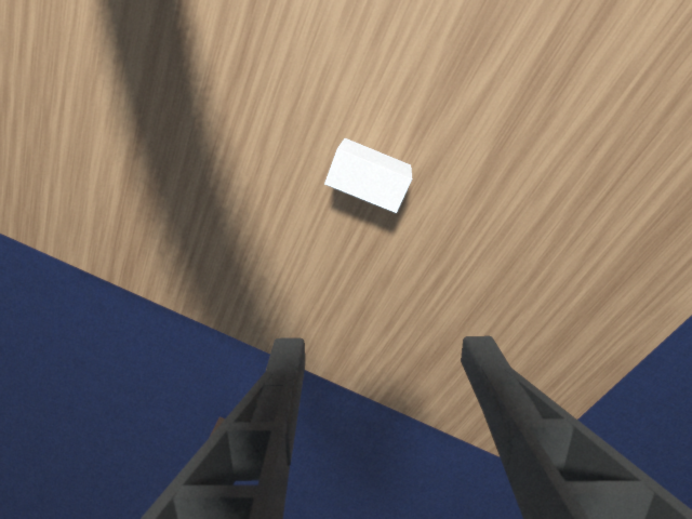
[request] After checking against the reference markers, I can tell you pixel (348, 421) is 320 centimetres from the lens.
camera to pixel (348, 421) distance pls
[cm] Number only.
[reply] 320
